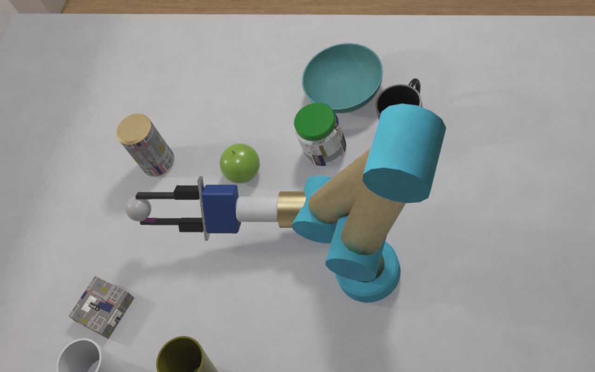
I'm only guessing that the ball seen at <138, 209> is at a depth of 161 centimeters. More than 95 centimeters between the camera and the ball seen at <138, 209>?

yes

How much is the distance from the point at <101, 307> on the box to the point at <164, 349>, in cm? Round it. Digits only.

21

